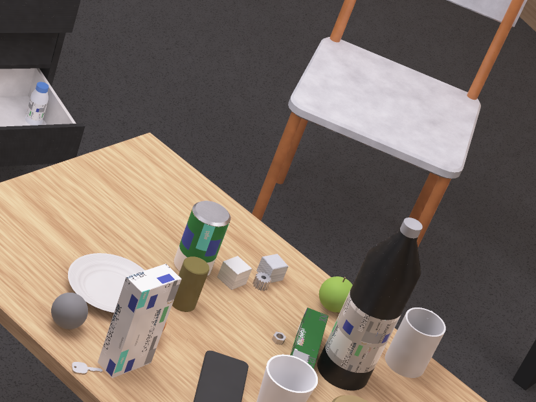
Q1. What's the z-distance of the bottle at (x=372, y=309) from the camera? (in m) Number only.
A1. 2.16

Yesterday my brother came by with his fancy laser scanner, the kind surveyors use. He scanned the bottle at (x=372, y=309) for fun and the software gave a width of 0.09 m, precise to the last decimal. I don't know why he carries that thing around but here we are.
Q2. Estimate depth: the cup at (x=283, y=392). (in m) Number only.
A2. 2.16

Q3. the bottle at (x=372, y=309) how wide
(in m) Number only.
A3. 0.09

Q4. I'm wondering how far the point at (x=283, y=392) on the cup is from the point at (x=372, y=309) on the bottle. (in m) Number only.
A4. 0.22

